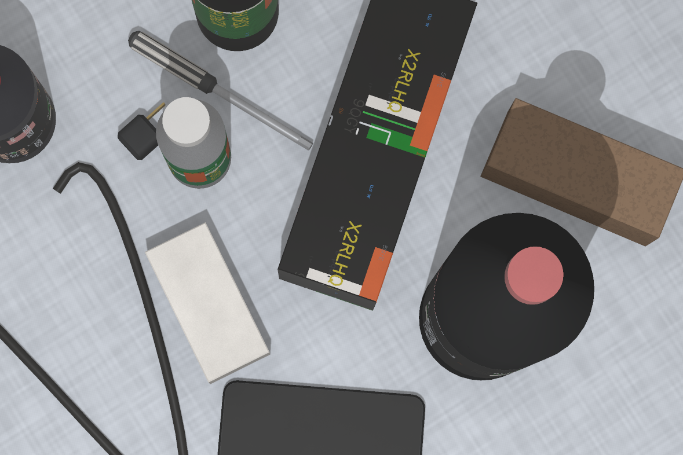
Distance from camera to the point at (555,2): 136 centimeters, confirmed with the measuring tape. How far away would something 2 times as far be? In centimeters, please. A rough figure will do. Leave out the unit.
272

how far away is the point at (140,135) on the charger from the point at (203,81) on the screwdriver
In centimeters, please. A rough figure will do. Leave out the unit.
6

